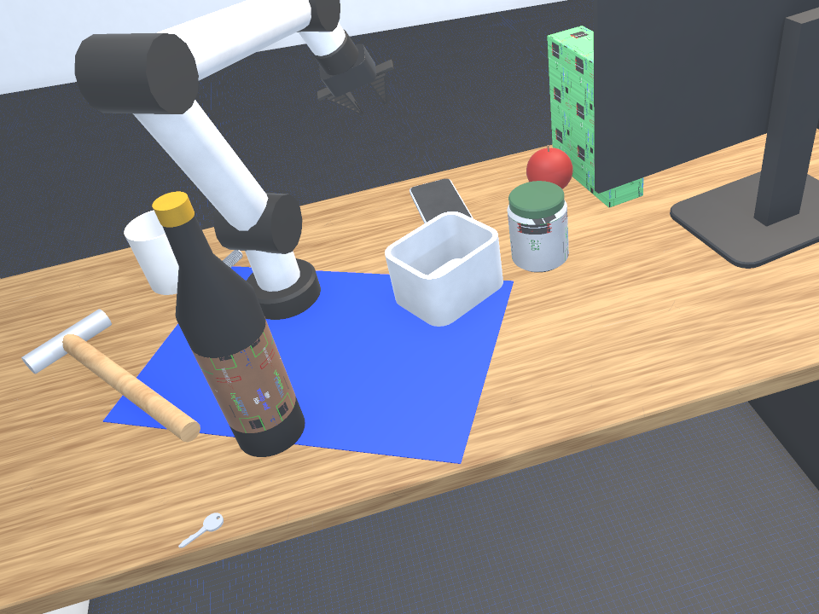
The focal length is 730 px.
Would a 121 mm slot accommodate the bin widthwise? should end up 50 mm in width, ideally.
no
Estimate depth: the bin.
about 995 mm
